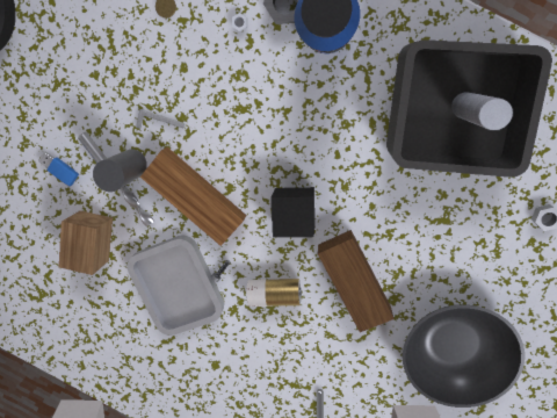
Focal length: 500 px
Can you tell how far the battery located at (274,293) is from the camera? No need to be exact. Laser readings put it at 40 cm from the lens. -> Using the given value, 40 cm.
